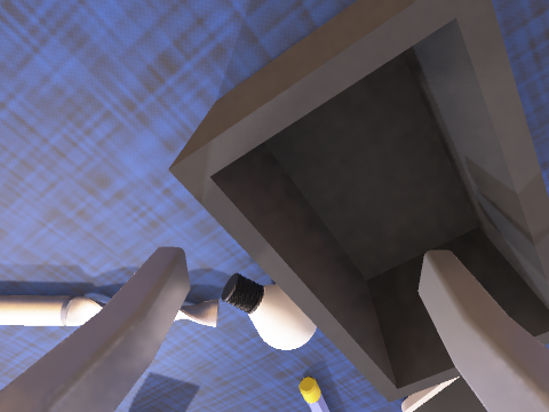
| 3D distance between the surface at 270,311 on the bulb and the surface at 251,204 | 6.5 centimetres |
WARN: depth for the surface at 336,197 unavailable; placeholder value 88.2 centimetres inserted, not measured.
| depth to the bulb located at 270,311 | 12.7 centimetres |
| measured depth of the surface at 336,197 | 12 centimetres |
